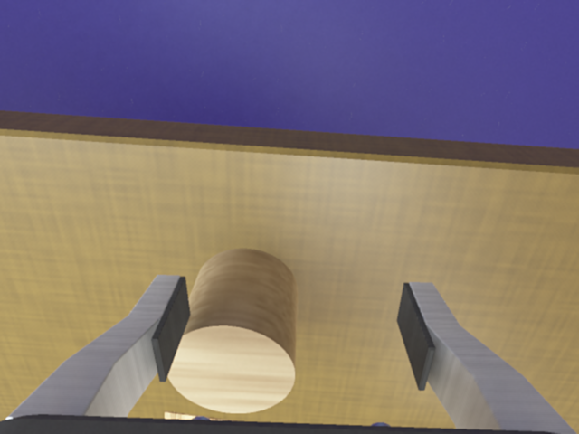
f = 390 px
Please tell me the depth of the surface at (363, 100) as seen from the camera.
0.934 meters
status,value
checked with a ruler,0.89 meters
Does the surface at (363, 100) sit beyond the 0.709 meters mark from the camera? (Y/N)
Y
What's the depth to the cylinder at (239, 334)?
0.129 meters
